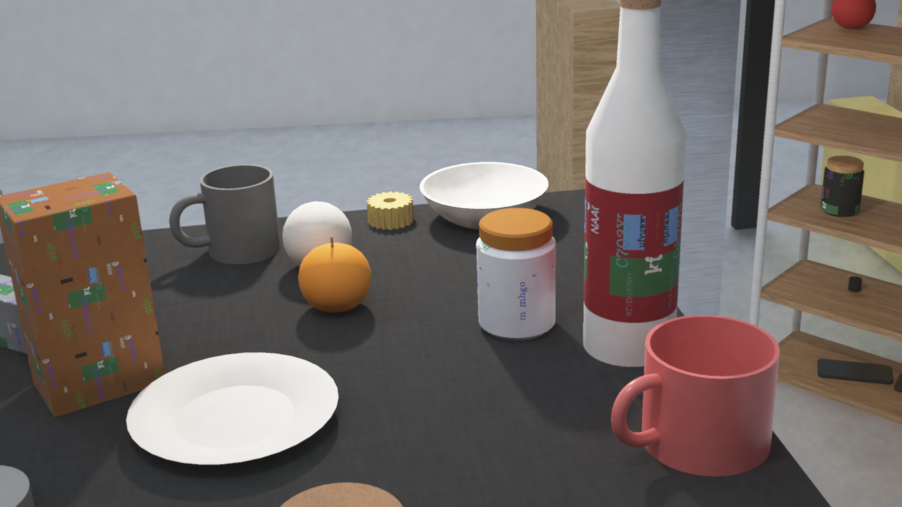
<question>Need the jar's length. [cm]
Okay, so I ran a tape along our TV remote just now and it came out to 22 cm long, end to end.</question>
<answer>11.2</answer>
